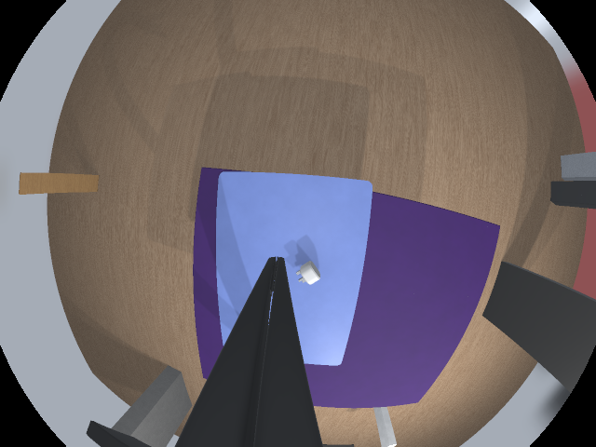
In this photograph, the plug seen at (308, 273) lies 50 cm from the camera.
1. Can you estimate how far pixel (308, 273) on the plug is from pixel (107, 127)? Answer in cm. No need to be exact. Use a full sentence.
Pixel (308, 273) on the plug and pixel (107, 127) are 283 cm apart.
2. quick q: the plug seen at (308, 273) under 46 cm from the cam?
no
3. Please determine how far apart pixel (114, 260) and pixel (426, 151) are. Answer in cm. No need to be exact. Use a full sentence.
The Euclidean distance from pixel (114, 260) to pixel (426, 151) measures 323 cm.
